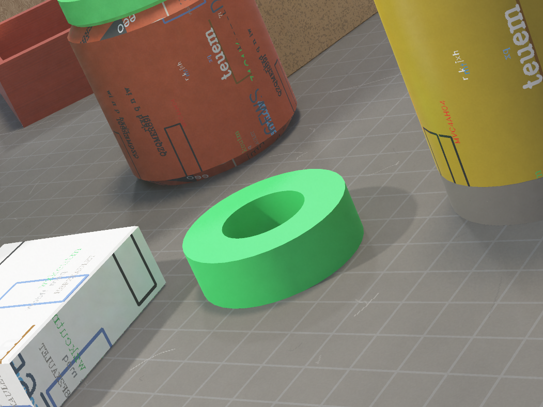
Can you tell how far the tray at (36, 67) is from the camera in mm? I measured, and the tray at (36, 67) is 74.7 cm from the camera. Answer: 747 mm
